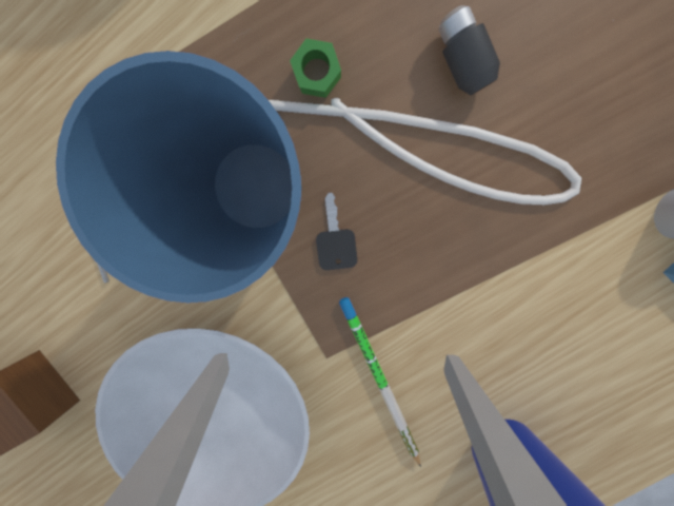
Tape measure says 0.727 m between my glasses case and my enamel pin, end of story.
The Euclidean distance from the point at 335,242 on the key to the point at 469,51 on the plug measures 0.13 m.
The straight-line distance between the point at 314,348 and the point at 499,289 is 0.135 m.
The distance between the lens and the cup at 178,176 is 0.171 m.
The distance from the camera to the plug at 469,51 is 0.175 m.
